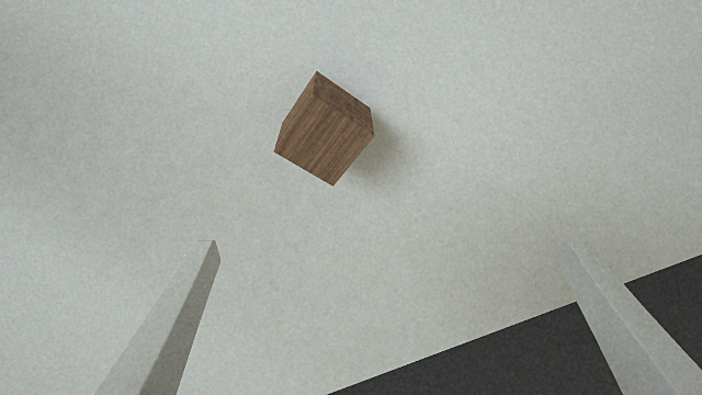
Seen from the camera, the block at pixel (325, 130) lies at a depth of 21.1 centimetres.
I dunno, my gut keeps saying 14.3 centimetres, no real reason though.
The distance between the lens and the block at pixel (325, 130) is 21.1 centimetres.
